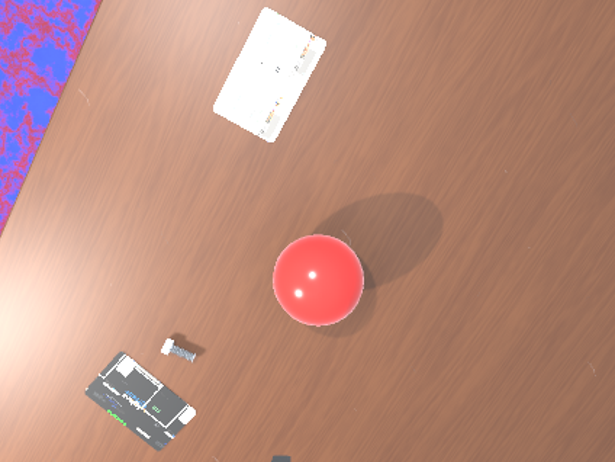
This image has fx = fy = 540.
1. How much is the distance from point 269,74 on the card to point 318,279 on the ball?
about 6.3 inches
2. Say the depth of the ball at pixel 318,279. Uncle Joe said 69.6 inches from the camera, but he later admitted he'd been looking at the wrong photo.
about 14.8 inches
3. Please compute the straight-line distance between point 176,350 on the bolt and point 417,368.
about 8 inches
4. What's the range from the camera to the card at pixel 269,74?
about 16 inches
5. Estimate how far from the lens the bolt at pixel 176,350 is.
about 17.6 inches
